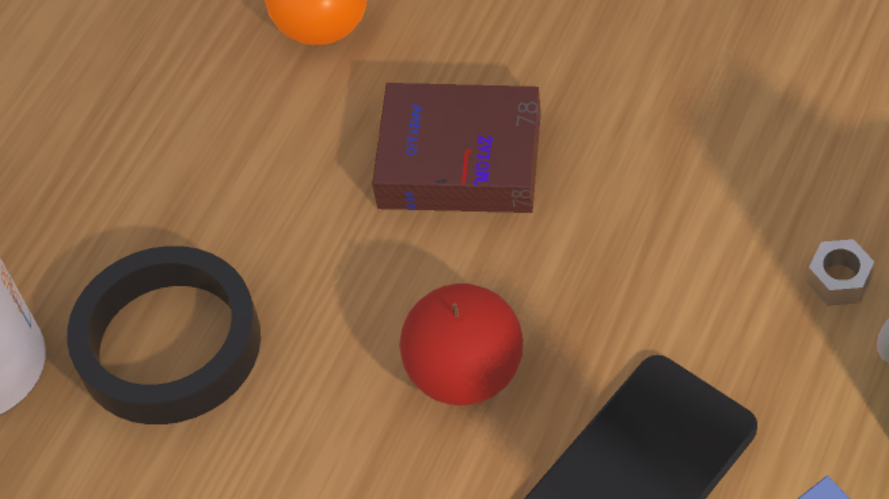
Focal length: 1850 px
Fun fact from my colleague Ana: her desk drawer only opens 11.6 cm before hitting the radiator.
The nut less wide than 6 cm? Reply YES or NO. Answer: YES
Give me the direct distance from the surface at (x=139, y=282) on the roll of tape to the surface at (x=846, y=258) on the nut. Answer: Roughly 39.4 cm
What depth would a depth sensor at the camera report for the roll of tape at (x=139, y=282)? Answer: Roughly 102.3 cm
